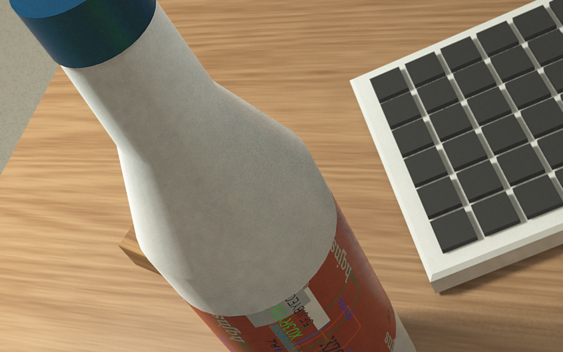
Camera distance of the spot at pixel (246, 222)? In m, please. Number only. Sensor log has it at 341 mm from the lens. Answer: 0.341
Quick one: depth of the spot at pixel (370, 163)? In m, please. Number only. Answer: 0.599
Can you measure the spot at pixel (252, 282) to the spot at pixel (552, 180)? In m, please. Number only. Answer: 0.237
